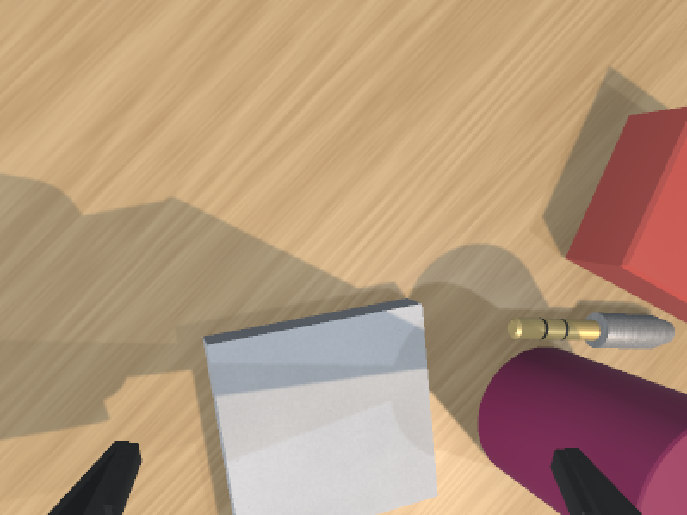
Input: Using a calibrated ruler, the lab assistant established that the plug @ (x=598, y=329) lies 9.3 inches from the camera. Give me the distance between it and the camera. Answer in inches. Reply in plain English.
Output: The depth is 9.3 inches.
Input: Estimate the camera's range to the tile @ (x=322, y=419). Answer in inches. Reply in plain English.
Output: That's 7.9 inches.
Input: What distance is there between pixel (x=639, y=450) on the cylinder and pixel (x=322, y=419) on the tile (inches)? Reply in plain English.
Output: I get 3.8 inches.
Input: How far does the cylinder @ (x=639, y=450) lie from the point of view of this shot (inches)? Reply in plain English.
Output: It's 6.5 inches away.
